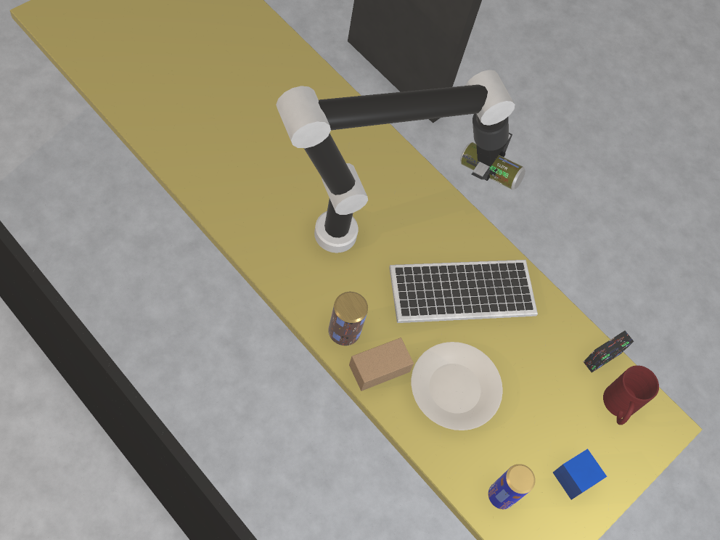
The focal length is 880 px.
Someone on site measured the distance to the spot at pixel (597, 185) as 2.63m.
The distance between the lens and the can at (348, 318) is 1.54m.
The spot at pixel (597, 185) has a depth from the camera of 2.63m.
